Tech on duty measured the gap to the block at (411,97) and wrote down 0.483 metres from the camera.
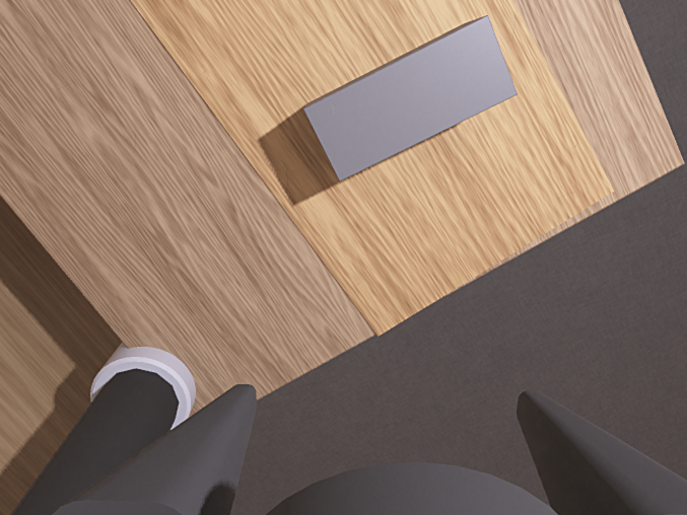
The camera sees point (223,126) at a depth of 0.577 metres.
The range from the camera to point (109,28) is 0.547 metres.
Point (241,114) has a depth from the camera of 0.573 metres.
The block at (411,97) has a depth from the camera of 0.483 metres.
